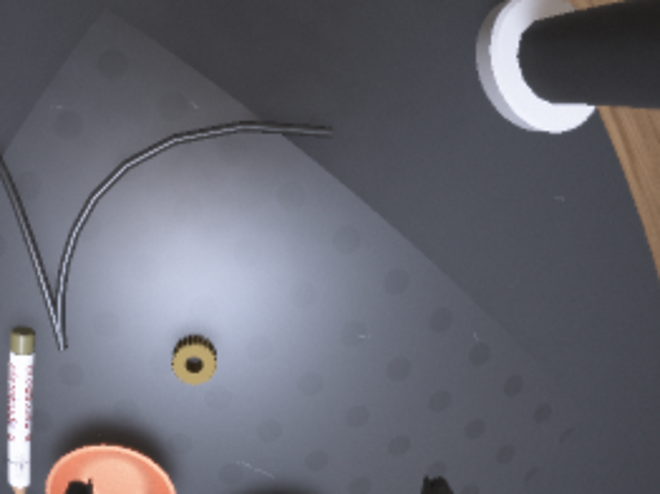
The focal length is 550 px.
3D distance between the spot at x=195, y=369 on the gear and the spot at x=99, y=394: 2.6 inches
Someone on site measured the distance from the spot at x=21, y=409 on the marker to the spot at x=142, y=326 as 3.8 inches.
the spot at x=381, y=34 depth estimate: 12.5 inches
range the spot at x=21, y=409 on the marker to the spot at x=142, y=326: 3.8 inches
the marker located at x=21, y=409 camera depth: 11.6 inches
